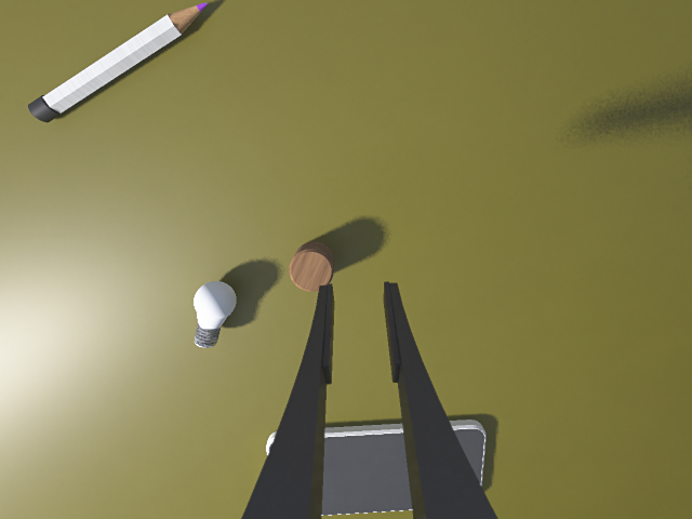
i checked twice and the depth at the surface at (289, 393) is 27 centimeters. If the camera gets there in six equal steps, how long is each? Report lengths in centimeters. It works out to 4.5 centimeters.
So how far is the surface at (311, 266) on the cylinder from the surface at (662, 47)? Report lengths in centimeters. I get 27.1 centimeters.
